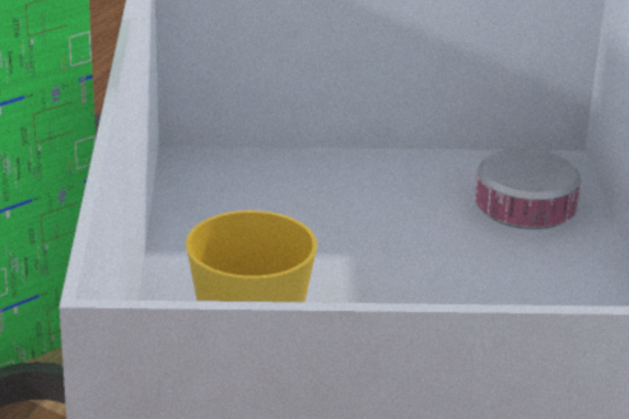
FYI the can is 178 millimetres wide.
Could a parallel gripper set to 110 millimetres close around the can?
No
